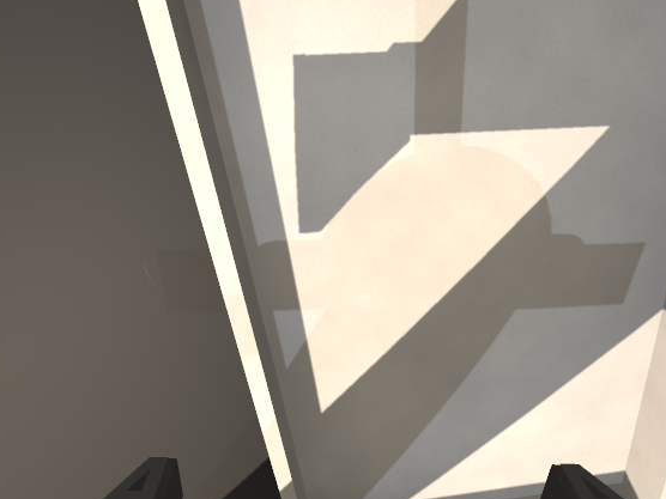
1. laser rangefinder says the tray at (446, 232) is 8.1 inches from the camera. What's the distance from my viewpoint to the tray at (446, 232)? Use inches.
8.1 inches
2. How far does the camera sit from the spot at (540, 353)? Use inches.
Approximately 9.5 inches
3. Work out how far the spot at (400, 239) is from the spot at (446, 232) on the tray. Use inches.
Approximately 0.7 inches
